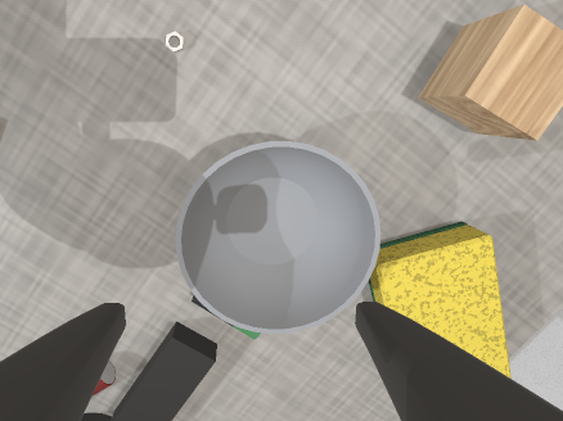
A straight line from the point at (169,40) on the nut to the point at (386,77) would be 12.9 centimeters long.
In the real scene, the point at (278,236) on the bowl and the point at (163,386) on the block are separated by 12.8 centimeters, point to point.
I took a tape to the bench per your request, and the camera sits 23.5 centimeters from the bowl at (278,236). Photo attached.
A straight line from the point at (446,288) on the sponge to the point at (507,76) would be 12.2 centimeters long.
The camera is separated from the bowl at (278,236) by 23.5 centimeters.
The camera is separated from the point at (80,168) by 21.1 centimeters.
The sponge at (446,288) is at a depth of 23.1 centimeters.
